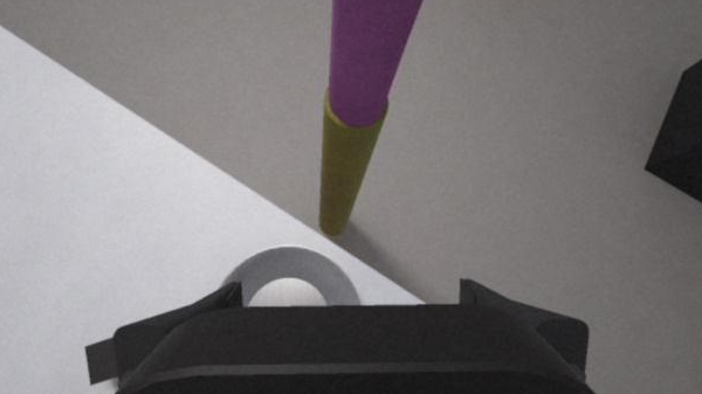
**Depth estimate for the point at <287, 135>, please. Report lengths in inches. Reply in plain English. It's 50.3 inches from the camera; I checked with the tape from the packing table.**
50.3 inches, as you mentioned.

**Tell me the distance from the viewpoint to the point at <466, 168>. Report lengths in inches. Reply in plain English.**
It's 51.2 inches away.

